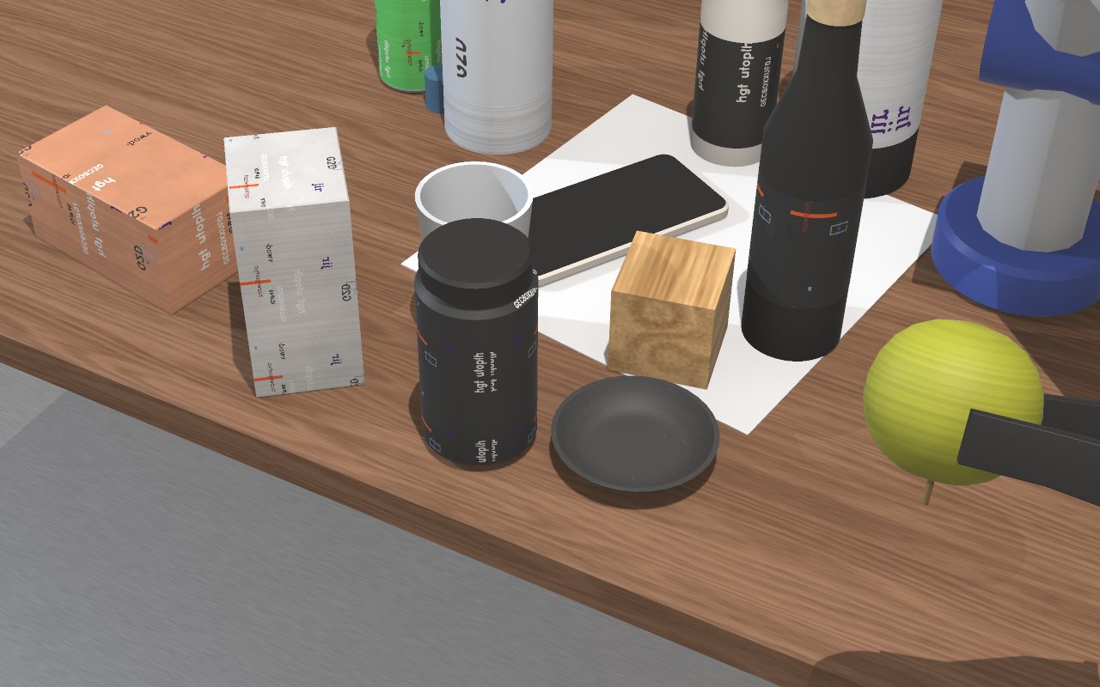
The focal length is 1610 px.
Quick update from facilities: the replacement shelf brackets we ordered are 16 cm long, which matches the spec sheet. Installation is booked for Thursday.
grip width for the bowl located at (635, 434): 9.2 cm
